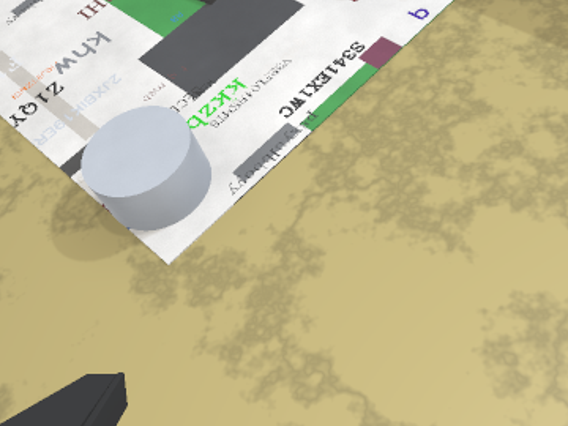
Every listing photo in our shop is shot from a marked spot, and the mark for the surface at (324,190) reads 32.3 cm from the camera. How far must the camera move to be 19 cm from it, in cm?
13.3 cm.

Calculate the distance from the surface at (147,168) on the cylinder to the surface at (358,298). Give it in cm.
11.1 cm.

